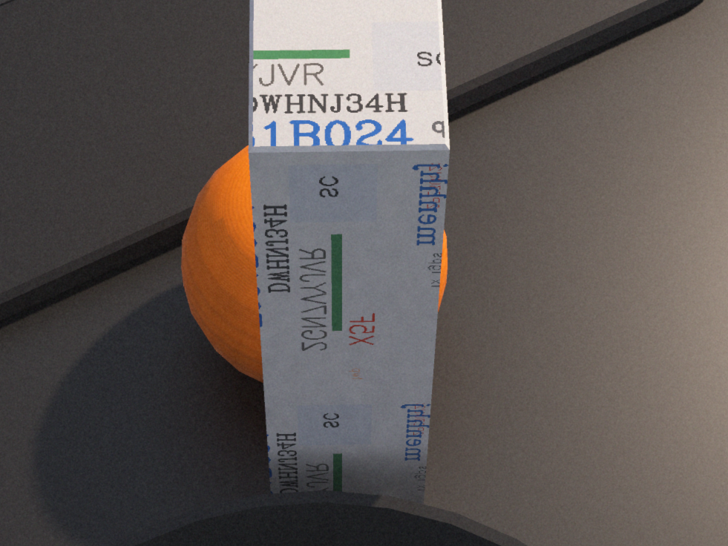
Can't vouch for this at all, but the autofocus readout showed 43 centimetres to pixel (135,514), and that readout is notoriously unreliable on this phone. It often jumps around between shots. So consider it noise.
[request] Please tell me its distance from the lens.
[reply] 55.8 centimetres.
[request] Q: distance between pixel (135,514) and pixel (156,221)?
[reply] 8.9 centimetres.
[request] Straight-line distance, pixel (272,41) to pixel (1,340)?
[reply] 23.2 centimetres.
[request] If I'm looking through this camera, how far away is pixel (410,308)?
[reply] 41.5 centimetres.
